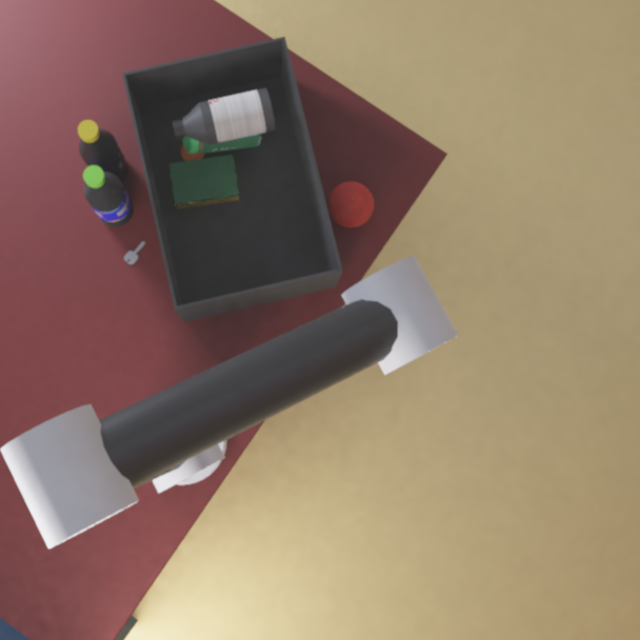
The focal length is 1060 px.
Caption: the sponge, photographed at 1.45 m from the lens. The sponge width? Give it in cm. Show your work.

Depth ≈ 145.0 cm (your figure)
Edge pixels: (201, 159), (207, 203)
Span in the image = √((207 − 201)² + (203 − 159)²) = 44 px
Real span = depth × span in the image / focal length = 145.0 × 44 / 1060 = 6.0 cm
